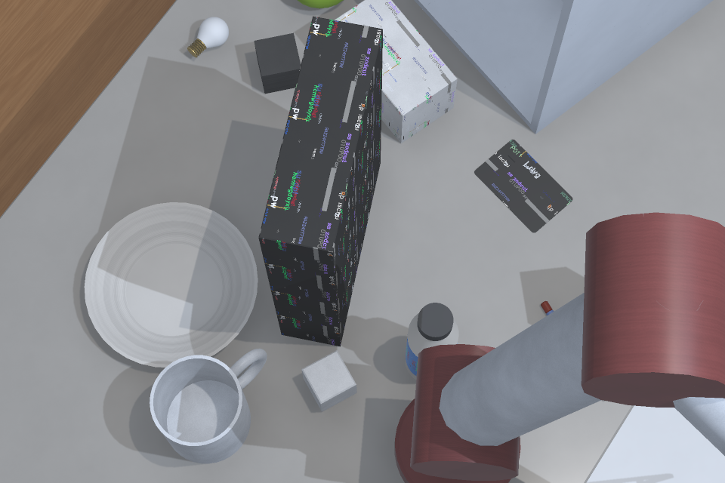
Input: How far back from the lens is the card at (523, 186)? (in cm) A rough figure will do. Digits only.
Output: 133
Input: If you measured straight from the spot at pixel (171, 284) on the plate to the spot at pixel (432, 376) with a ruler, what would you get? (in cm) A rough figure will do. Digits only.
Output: 33
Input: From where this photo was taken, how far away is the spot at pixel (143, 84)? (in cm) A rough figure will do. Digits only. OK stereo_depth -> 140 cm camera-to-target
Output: 140
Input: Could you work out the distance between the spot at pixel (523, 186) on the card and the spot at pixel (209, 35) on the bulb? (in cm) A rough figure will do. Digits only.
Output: 35
